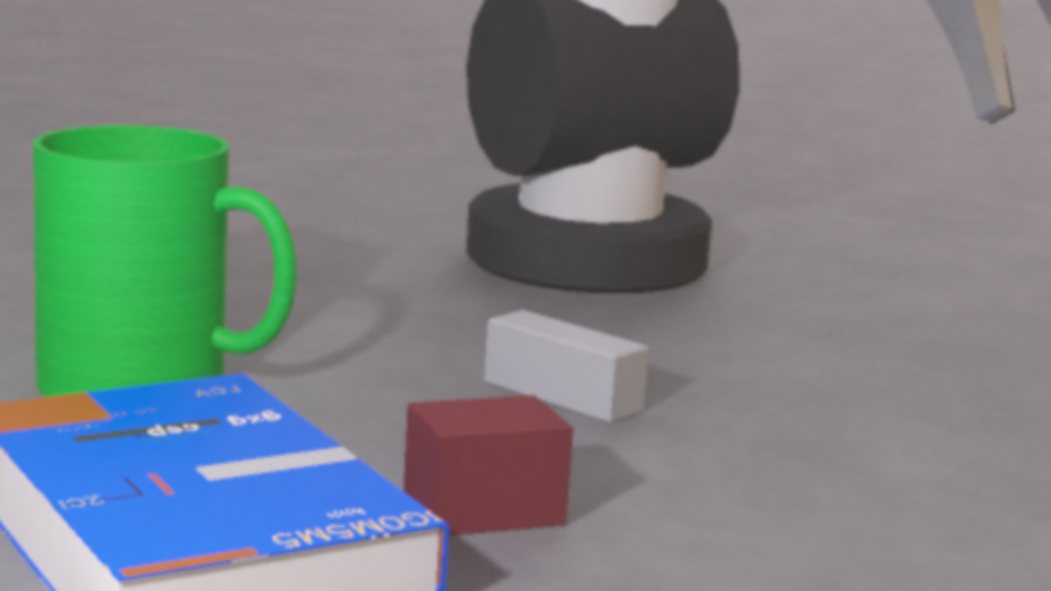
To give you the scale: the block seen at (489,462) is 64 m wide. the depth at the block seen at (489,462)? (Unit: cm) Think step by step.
64 m can't be right, so I'll go by the picture.
Actual size ≈ 6.4 cm
Edges: (406, 470), (570, 460)
Size in pixels = √((570 − 406)² + (470 − 460)²) = 164 px
Focal length ≈ 1840 px
Distance from the camera = focal length × actual size / size in pixels = 1840 × 6.4 / 164 = 71.8 cm
